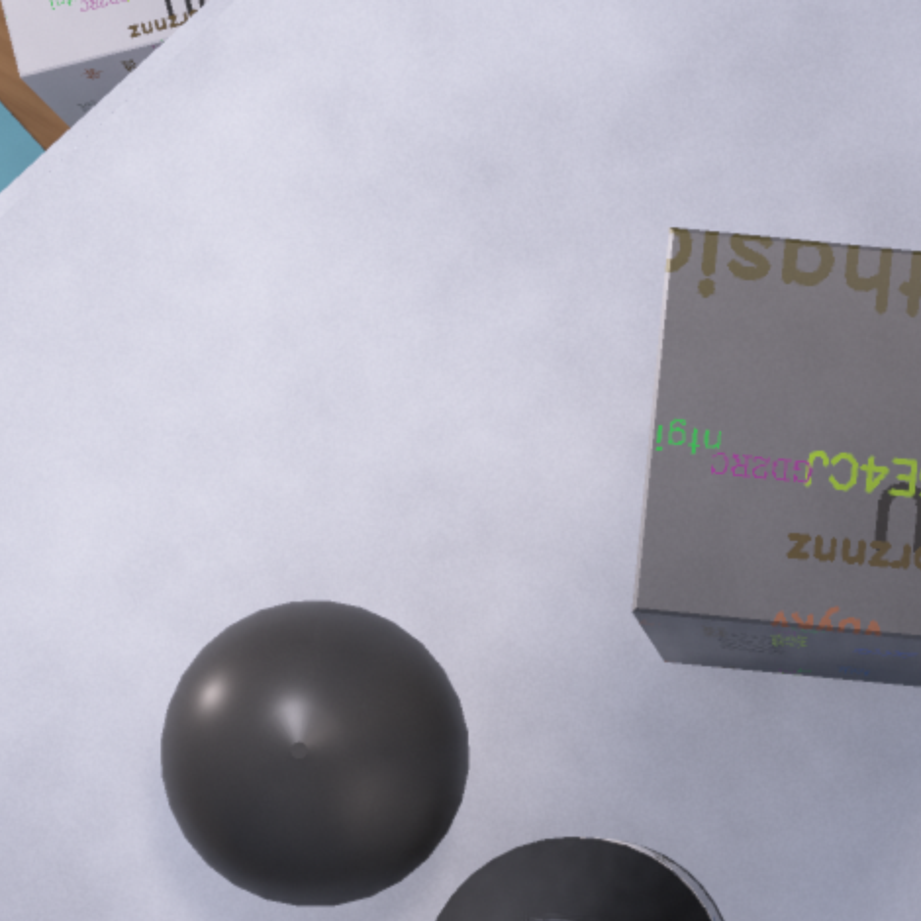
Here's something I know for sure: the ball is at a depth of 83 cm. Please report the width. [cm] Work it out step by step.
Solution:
Depth = 83.0 cm (given)
Edges: (177, 822), (450, 685)
Size in the image = √((450 - 177)² + (822 - 685)²) = 305 px
Focal length ≈ 4650 px
Real size = depth · size in the image / focal length = 83.0 · 305 / 4650 = 5.4 cm
